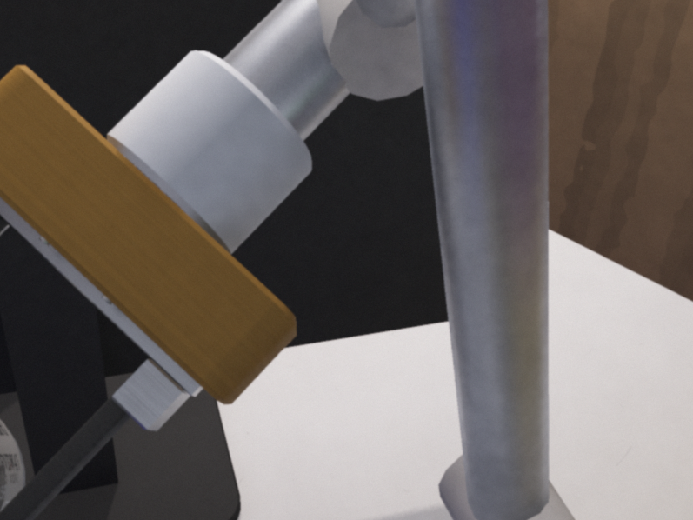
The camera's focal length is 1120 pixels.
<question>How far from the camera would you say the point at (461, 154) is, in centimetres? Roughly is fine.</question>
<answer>43</answer>
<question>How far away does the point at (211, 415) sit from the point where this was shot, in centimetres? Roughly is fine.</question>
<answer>85</answer>
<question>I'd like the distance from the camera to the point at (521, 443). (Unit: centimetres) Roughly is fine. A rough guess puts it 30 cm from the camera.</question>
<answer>58</answer>
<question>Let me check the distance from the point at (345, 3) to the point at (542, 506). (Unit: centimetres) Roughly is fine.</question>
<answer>33</answer>
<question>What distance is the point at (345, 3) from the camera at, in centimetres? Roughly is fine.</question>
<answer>44</answer>
